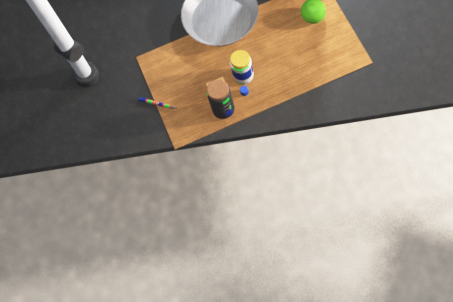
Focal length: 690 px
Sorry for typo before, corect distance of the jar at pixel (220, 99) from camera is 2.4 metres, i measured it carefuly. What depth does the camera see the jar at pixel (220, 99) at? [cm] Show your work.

Distance = 240.0 cm (from the question)
So the depth is 240.0 cm.
